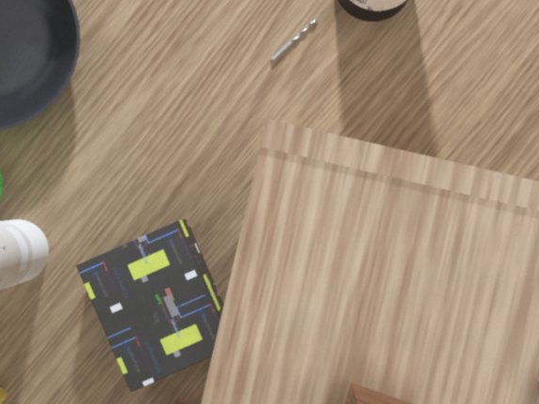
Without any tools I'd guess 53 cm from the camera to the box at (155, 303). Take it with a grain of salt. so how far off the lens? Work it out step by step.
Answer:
Physical size ≈ 10.3 cm
Endpoints: (103, 328), (213, 280)
Apparent size = √((213 − 103)² + (328 − 280)²) = 120 px
Focal length ≈ 670 px
Distance = focal length × physical size ÷ apparent size = 670 × 10.3 ÷ 120 = 57.5 cm
